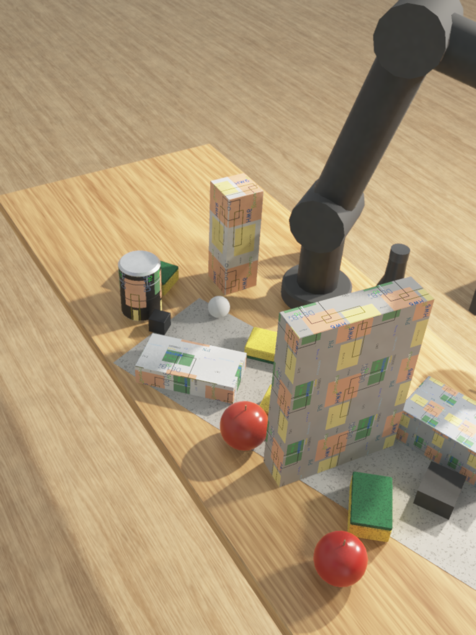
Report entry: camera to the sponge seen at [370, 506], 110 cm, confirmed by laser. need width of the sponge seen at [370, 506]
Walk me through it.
Distance from the camera = 110.0 cm (from the question)
Edge pixels: (349, 505), (392, 507)
Apparent size = √((392 − 349)² + (507 − 505)²) = 43 px
Focal length ≈ 730 px
True size = distance from the camera × apparent size / focal length = 110.0 × 43 / 730 = 6.5 cm
